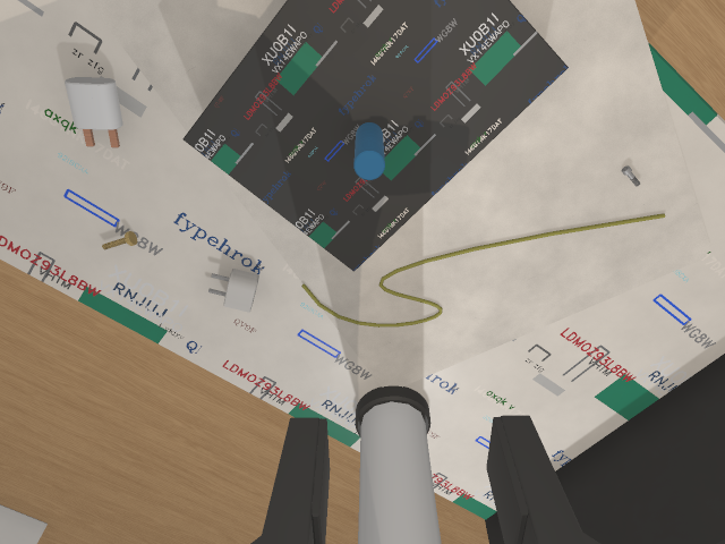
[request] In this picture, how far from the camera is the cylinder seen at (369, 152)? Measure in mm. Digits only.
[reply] 370
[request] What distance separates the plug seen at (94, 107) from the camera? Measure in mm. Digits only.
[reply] 468
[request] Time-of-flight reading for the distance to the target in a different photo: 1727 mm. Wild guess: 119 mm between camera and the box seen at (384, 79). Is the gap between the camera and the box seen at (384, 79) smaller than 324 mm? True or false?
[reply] false
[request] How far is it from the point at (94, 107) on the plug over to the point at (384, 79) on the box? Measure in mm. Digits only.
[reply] 248
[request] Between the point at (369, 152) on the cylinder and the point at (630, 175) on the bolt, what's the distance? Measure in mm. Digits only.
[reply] 279
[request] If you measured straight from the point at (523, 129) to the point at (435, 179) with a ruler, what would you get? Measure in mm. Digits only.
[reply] 111
